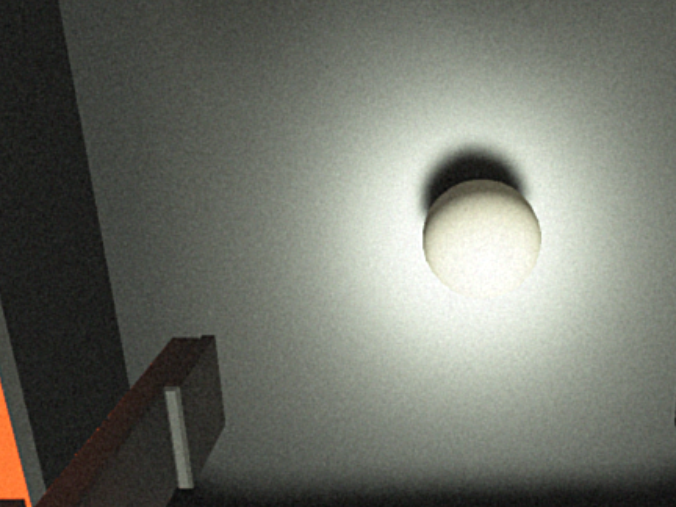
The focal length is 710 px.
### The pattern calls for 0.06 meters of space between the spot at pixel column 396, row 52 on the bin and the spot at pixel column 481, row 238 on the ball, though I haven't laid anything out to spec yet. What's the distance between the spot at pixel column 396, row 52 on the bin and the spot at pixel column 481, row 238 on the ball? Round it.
roughly 0.07 meters

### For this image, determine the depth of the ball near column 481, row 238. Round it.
Roughly 0.22 meters from the viewpoint.

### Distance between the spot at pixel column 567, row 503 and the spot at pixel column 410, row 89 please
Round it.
0.18 meters or so.

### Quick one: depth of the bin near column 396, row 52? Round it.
0.24 meters.

